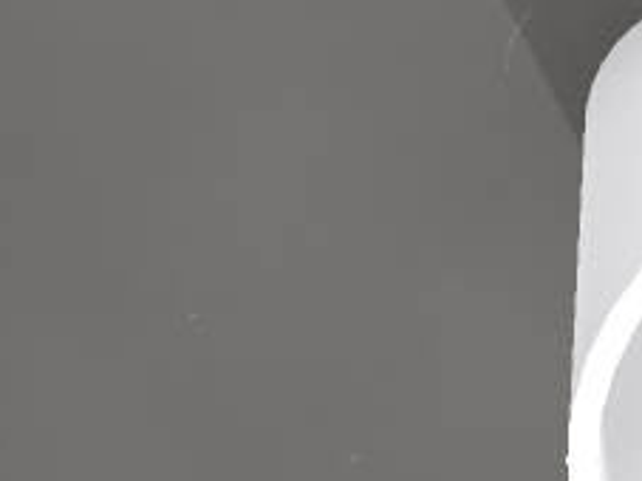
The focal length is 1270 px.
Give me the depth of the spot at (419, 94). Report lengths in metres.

0.231 metres

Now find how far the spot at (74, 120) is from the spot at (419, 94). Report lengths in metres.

0.064 metres

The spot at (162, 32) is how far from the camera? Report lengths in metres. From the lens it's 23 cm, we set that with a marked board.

0.23 metres

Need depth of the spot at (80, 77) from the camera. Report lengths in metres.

0.235 metres

